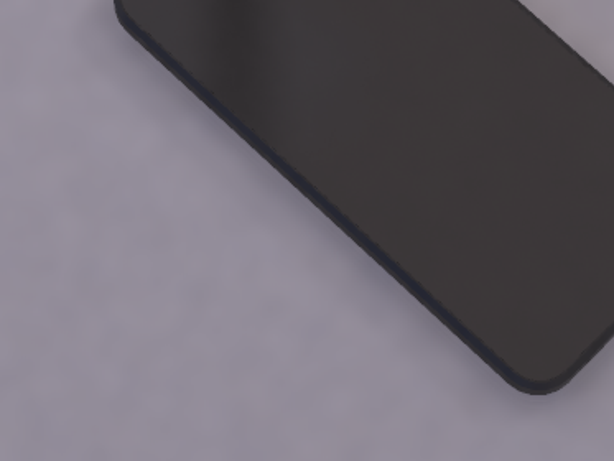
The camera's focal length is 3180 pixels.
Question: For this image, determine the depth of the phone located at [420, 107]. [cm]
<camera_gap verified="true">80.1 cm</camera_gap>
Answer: 80.1 cm.

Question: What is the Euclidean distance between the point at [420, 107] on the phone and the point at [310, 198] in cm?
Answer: 3.6 cm.

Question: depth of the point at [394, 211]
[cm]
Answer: 79.3 cm.

